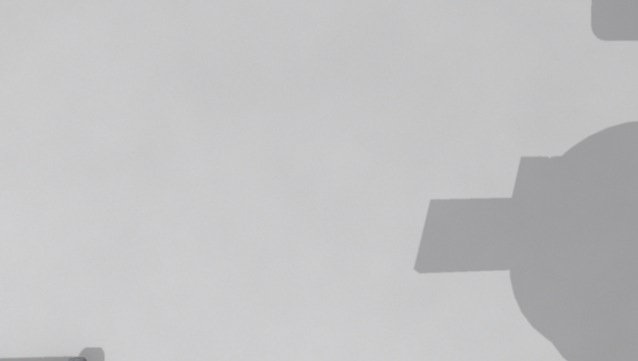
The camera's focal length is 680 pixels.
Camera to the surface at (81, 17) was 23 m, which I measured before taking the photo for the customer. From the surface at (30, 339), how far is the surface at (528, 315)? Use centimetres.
15.8 cm.
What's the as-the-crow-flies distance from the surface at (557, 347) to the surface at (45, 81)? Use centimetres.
18.9 cm.
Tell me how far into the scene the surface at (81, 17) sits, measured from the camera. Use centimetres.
It looks closer to 23 cm, so I'd double-check that 23 m.
